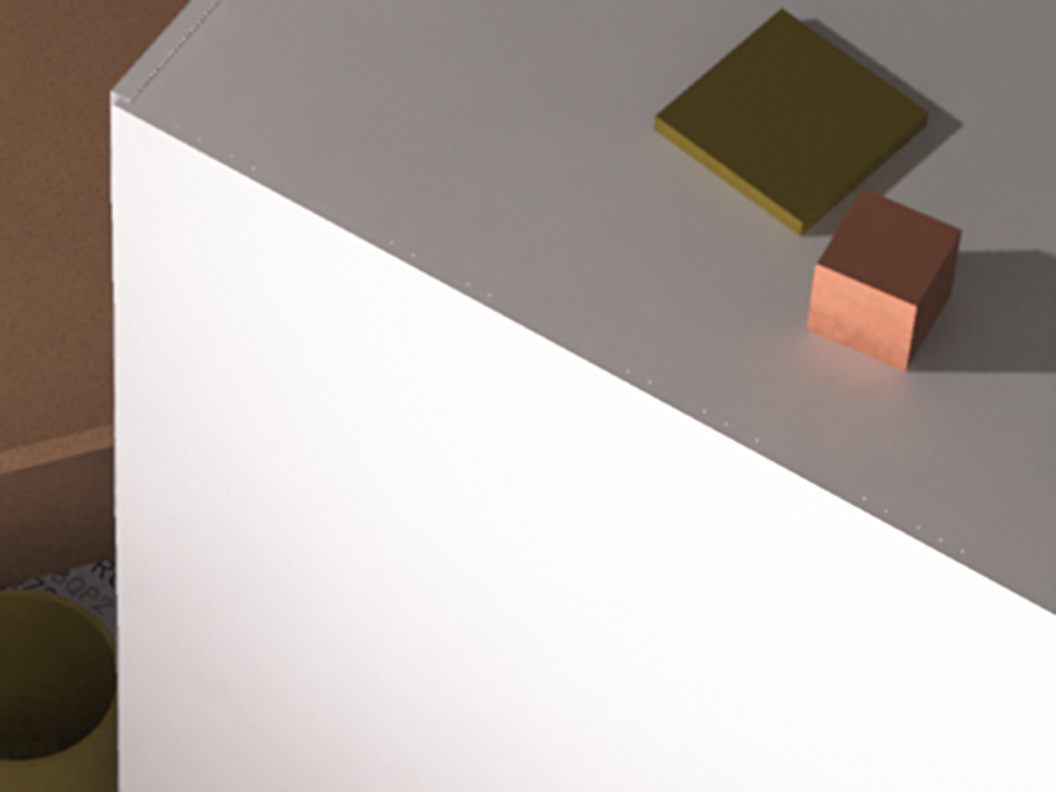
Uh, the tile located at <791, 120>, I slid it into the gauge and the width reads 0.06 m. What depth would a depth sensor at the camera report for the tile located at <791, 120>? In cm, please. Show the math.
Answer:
Actual size = 6.0 cm (from the question)
Edges: (715, 65), (867, 177)
Size in pixels = sqrt((867 - 715)^2 + (177 - 65)^2) = 189 px
Focal length ≈ 6340 px
Depth = focal length * actual size / size in pixels = 6340 * 6.0 / 189 = 201.3 cm
